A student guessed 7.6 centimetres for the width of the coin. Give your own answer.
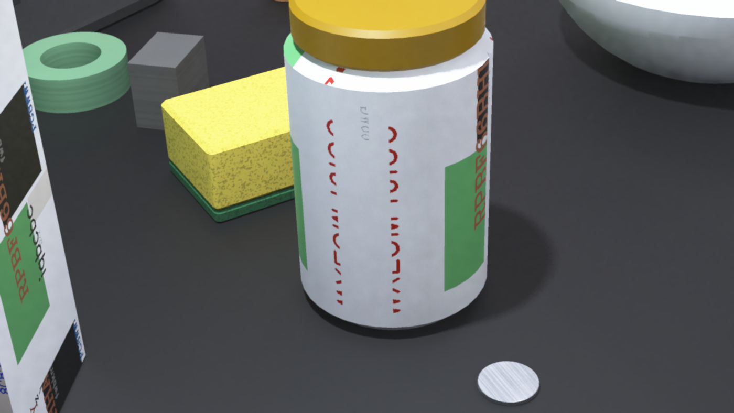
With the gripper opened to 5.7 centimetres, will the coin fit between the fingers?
Yes.
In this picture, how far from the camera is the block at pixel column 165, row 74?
58.3 centimetres.
